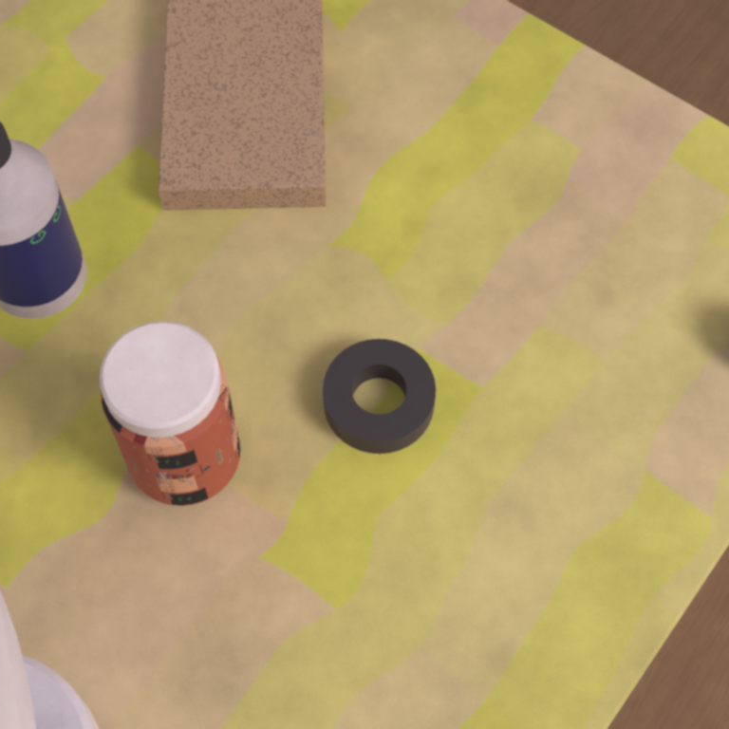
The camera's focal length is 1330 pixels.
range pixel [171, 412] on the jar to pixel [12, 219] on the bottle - 15.2 cm
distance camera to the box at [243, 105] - 86 cm
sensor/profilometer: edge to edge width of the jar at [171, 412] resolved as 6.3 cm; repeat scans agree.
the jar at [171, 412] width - 6.3 cm
